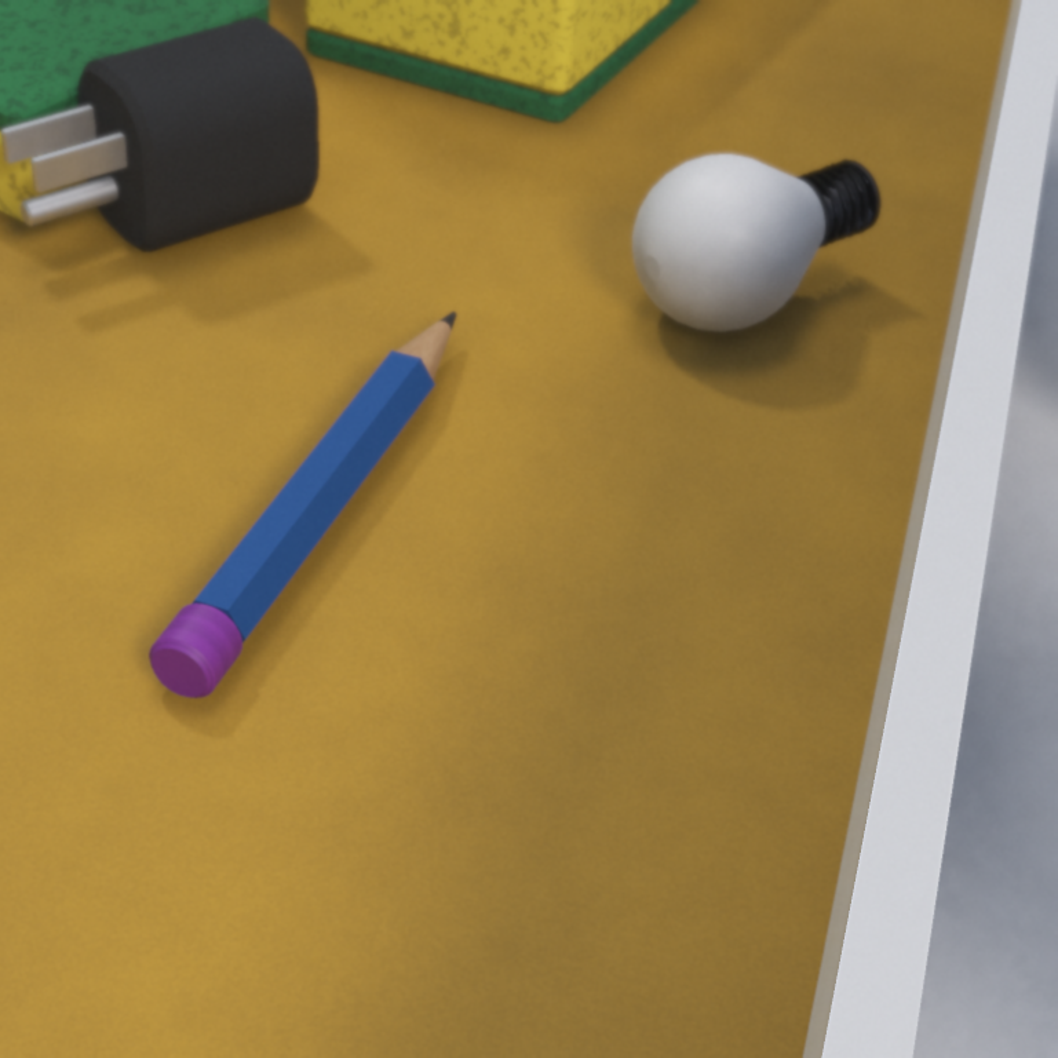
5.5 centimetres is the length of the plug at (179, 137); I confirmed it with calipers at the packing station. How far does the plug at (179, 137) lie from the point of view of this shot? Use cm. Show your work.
Actual size ~ 5.5 cm (given)
Edges: (33, 180), (317, 102)
Apparent size = sqrt((317 - 33)**2 + (180 - 102)**2) = 295 px
Focal length ~ 2020 px
Depth = focal length * actual size / apparent size = 2020 * 5.5 / 295 = 37.7 cm
